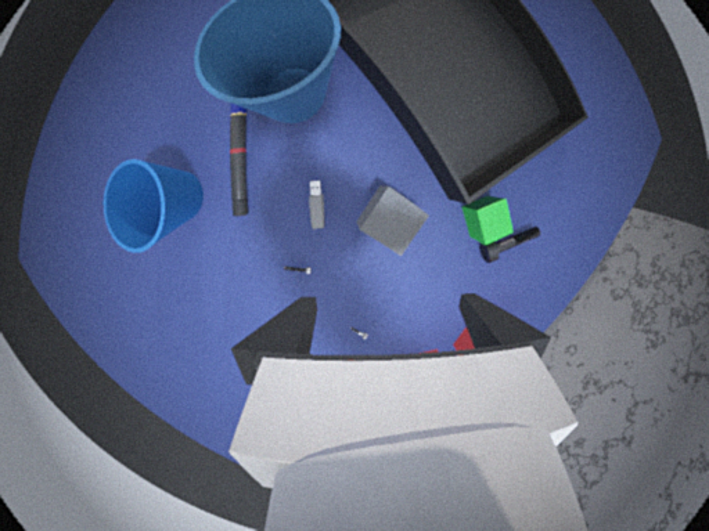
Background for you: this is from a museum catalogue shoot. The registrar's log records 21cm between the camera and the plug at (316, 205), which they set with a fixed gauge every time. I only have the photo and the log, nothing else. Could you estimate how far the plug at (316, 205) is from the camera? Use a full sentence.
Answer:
The camera sees the plug at (316, 205) at a depth of 21cm.
